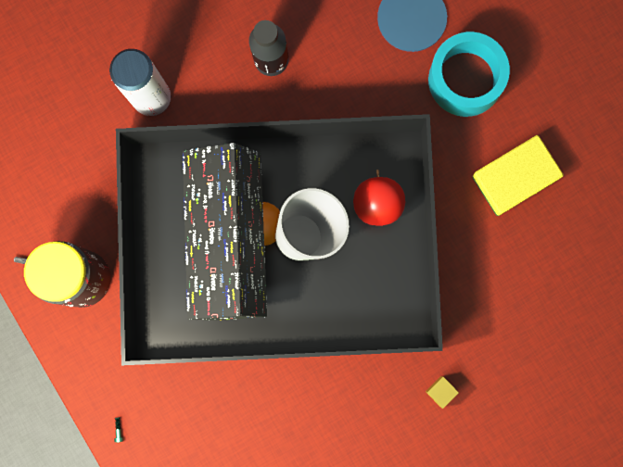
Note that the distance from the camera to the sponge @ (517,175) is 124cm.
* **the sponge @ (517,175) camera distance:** 124cm
